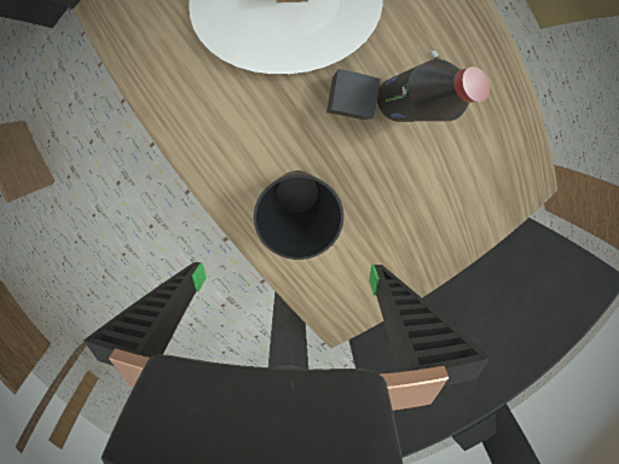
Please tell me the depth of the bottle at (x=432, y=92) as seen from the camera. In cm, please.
19.1
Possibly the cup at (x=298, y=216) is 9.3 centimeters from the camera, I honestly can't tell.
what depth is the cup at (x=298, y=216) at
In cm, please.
35.6
